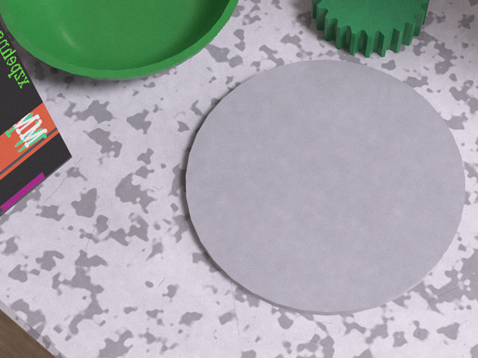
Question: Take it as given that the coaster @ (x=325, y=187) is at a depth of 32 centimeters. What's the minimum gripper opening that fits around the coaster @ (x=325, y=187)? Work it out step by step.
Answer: Depth = 32.0 cm (given)
Edges: (186, 187), (465, 187)
Size in the image = 465 - 186 = 279 px
Focal length: about 820 px
Actual size = depth * size in the image / focal length = 32.0 * 279 / 820 = 10.9 cm
